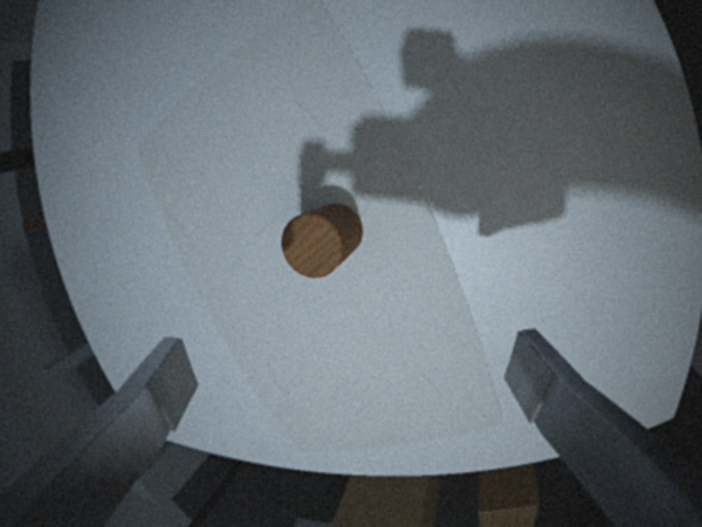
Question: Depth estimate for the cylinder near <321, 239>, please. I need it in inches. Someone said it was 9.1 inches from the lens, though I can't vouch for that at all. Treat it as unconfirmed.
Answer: 6.6 inches

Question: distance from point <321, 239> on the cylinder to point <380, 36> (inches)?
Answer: 5.6 inches

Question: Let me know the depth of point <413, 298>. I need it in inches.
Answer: 8.4 inches

